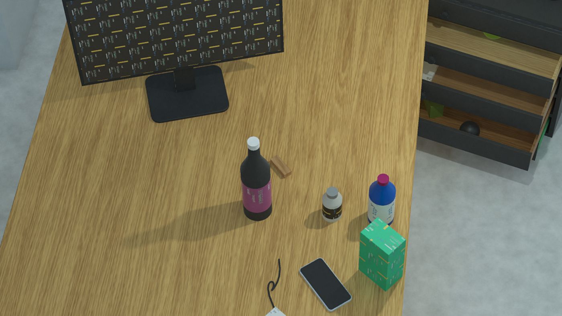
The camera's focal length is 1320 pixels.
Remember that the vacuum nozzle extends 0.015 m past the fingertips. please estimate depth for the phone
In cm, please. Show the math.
True size ≈ 7.0 cm
Edge pixels: (314, 292), (336, 276)
Apparent size = √((336 − 314)² + (292 − 276)²) = 27 px
Distance = focal length × true size ÷ apparent size = 1320 × 7.0 ÷ 27 = 342.2 cm
